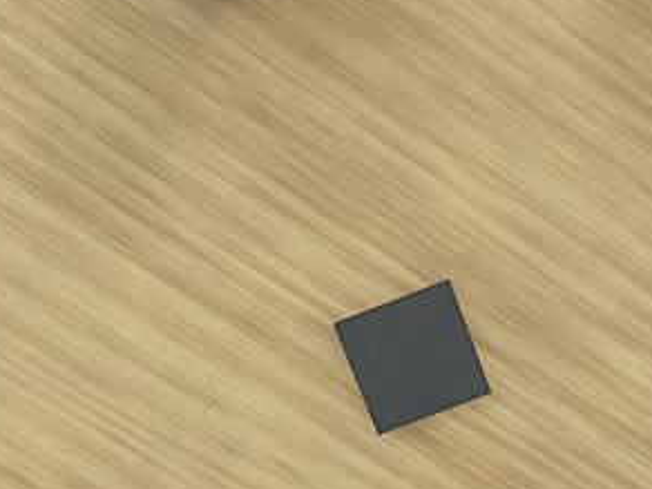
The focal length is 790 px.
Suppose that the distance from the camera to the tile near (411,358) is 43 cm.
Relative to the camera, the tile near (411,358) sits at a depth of 43 cm.
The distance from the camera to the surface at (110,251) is 43.8 cm.
